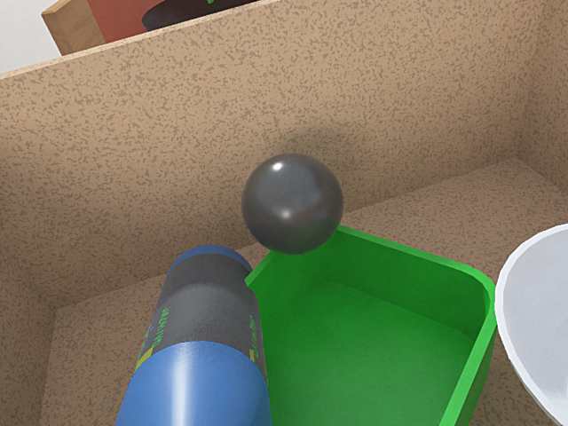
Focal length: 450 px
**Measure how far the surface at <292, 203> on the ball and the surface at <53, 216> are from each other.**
Measured in 3D, the distance from the surface at <292, 203> on the ball to the surface at <53, 216> is 167 mm.

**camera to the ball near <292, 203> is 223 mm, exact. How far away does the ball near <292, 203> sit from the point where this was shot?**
Seen from the camera, the ball near <292, 203> lies at a depth of 223 mm.

